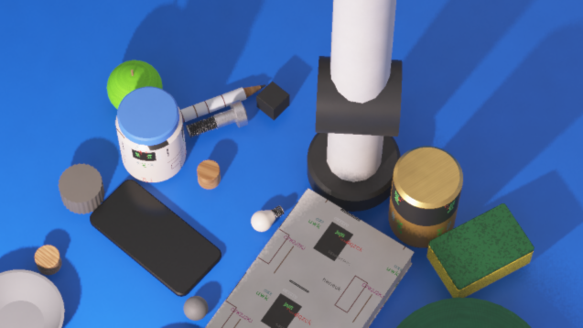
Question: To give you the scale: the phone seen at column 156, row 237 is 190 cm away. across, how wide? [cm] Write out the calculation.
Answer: Distance from the camera = 190.0 cm (your figure)
Edge pixels: (135, 261), (175, 213)
Size in the image = √((175 - 135)² + (261 - 213)²) = 62 px
Focal length ≈ 1710 px
Actual size = distance from the camera × size in the image / focal length = 190.0 × 62 / 1710 = 6.9 cm
